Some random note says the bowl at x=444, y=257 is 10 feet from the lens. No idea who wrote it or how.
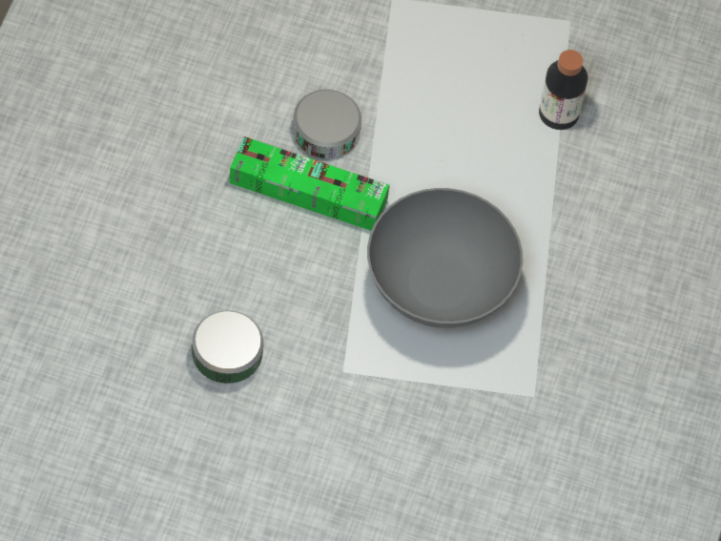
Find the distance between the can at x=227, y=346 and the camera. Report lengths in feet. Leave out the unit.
12.1
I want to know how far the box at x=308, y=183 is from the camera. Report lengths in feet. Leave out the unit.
12.4
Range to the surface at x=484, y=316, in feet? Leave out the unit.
12.1
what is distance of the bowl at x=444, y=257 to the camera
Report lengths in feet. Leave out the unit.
12.4
